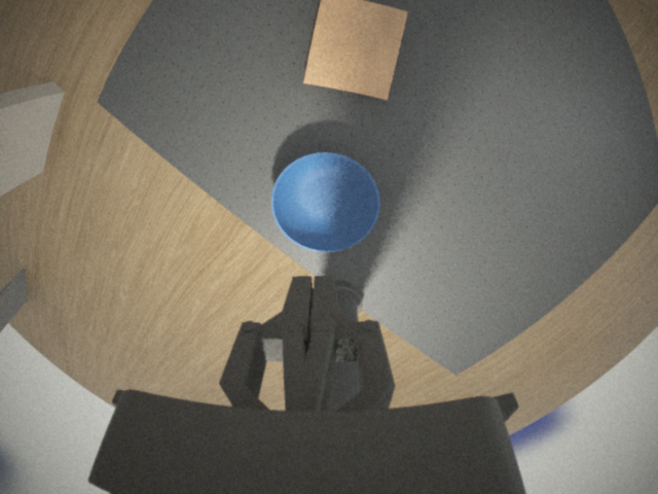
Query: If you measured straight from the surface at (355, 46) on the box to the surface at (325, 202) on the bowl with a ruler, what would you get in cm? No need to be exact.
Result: about 23 cm
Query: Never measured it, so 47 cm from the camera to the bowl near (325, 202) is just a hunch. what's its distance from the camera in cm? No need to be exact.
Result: about 44 cm
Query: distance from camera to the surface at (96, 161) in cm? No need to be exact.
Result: about 115 cm
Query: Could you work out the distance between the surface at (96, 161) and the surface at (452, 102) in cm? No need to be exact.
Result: about 163 cm
